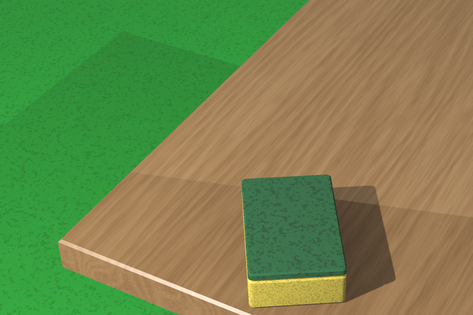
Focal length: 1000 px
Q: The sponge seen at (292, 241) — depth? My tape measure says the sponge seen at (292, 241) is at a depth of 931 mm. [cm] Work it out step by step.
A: Distance = 93.1 cm (given)
There's nothing to calculate: the depth is 93.1 cm.
